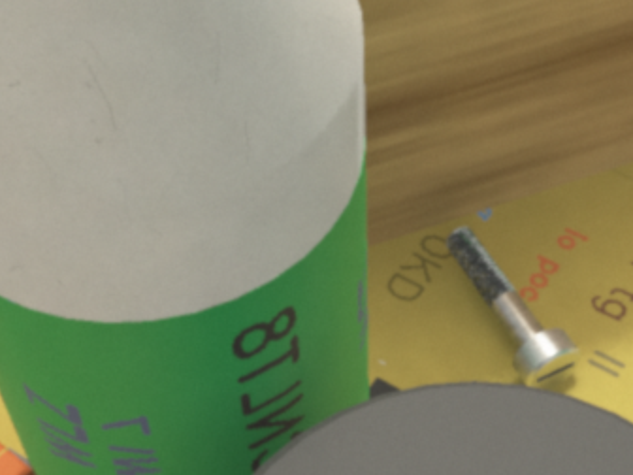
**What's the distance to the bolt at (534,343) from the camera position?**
313 mm

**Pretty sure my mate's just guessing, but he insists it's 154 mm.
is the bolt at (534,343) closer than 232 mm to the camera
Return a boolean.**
False

